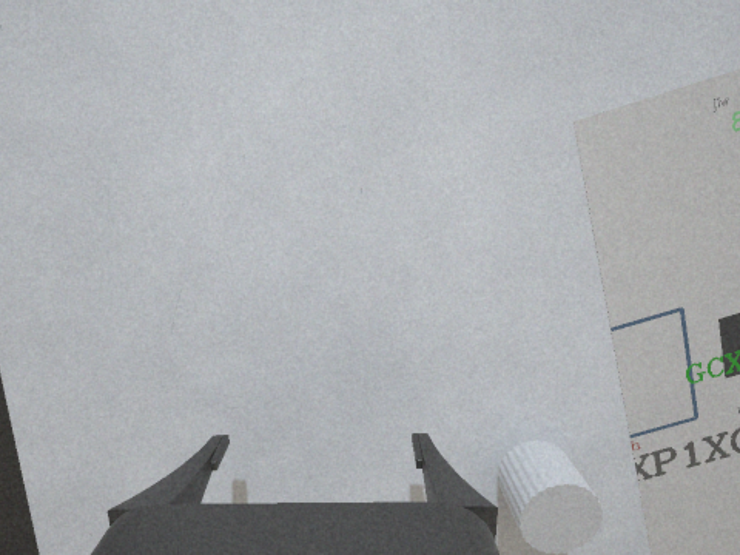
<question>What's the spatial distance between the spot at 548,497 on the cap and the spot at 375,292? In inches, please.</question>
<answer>4.1 inches.</answer>
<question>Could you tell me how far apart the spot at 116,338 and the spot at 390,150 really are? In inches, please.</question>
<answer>5.2 inches.</answer>
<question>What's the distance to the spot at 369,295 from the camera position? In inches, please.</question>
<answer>7.3 inches.</answer>
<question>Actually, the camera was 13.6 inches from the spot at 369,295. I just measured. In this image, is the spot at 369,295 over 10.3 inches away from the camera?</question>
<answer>Yes.</answer>
